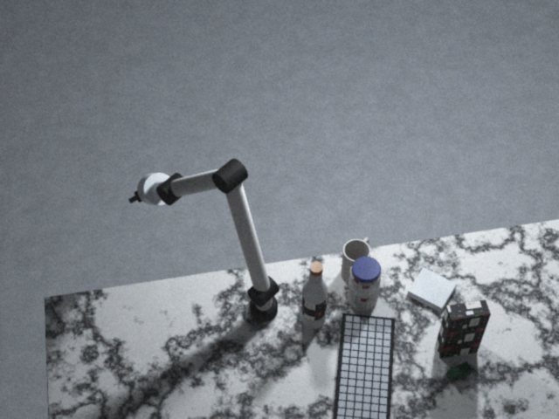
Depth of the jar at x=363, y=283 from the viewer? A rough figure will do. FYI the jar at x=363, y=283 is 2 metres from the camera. 2 metres
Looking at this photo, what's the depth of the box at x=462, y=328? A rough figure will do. 1.9 metres
